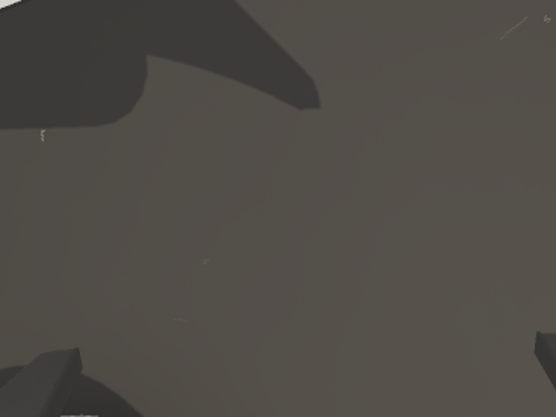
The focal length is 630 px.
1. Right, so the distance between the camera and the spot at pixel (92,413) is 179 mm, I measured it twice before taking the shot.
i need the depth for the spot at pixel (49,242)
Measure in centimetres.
roughly 17.4 centimetres
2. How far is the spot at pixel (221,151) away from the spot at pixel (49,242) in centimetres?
roughly 5.4 centimetres
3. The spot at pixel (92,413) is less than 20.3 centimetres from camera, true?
yes
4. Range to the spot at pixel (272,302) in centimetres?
roughly 17.3 centimetres
